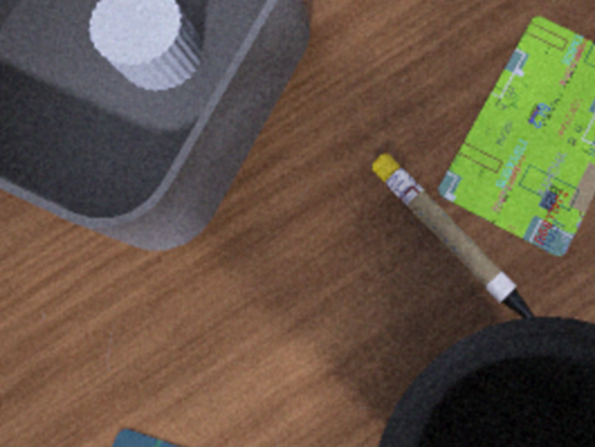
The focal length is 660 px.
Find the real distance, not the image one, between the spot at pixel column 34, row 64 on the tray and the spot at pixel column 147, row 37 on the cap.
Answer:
Approx. 2.3 inches
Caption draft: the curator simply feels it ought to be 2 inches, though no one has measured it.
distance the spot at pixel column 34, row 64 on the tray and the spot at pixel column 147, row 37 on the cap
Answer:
Approx. 2.3 inches
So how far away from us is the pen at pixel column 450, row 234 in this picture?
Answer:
Approx. 9.3 inches
